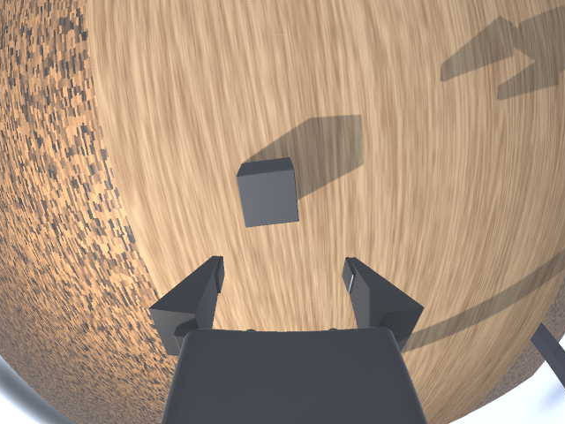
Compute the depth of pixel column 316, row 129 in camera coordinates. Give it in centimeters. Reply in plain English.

About 27.1 centimeters from the camera.

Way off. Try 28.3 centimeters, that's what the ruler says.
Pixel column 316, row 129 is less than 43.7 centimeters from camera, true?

Yep.

